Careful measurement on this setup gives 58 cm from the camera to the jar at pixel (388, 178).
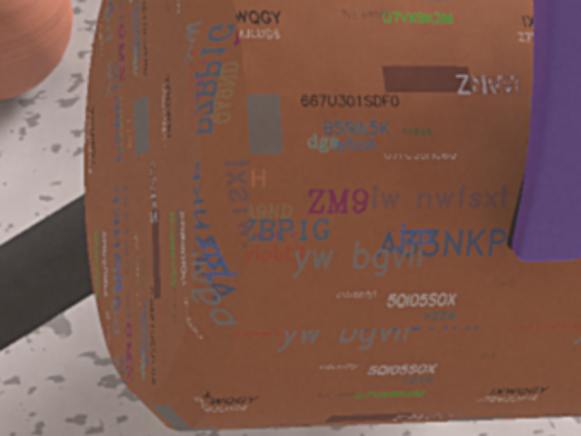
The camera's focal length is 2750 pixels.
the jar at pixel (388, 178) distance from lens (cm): 58
